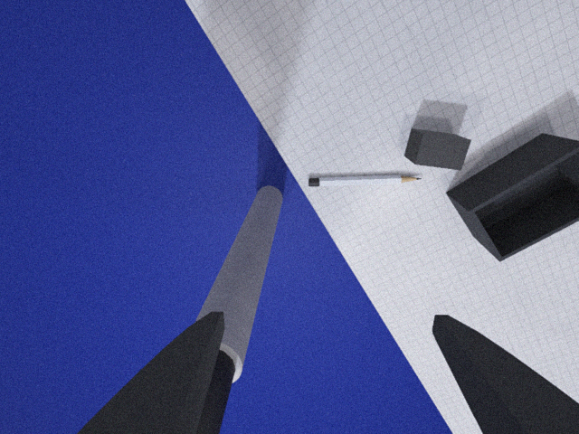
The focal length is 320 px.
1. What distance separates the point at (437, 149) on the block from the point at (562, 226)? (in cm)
About 13.7 cm.
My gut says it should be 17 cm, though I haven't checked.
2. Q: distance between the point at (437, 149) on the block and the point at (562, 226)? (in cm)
About 13.7 cm.
